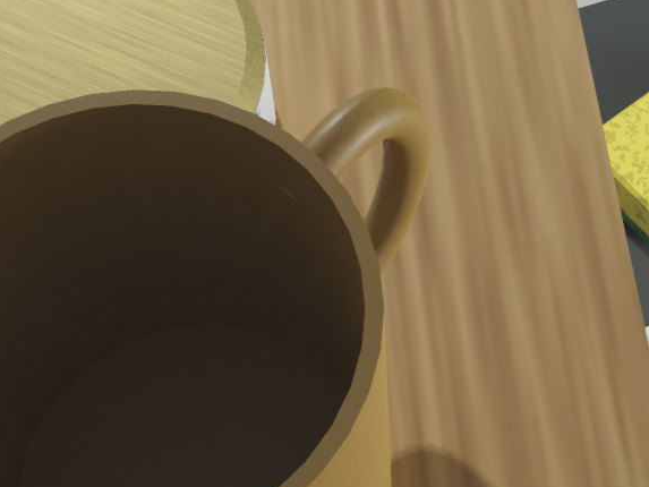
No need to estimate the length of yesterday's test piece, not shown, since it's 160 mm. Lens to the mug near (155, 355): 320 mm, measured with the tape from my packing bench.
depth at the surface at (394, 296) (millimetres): 328
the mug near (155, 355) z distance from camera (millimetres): 320
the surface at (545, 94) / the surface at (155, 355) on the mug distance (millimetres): 121
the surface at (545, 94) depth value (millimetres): 353
